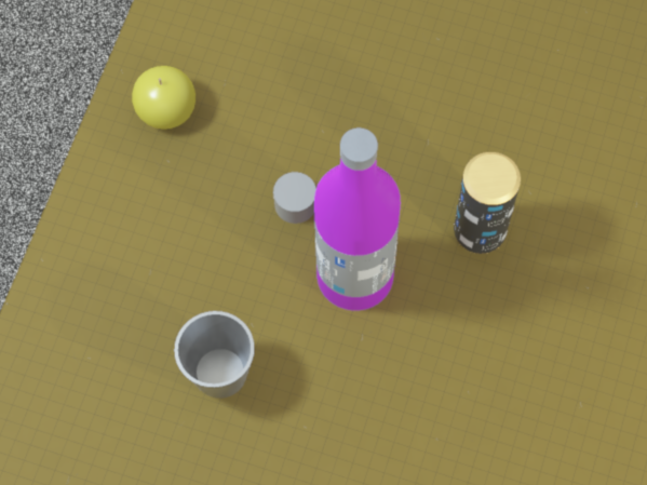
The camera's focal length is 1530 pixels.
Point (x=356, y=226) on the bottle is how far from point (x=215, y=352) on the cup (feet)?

0.8

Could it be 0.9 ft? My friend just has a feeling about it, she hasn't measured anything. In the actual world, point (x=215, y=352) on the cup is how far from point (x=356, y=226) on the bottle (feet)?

0.8

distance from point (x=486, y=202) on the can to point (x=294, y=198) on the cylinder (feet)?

0.7

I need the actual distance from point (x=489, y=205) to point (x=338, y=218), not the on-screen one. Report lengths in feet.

0.5

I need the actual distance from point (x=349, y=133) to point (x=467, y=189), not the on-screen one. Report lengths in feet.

0.7

